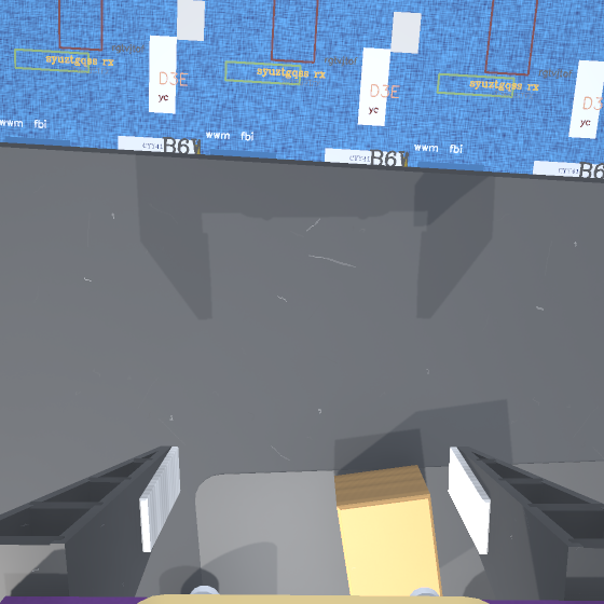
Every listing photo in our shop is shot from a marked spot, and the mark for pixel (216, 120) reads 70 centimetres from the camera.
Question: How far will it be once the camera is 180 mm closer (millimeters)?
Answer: 520 mm

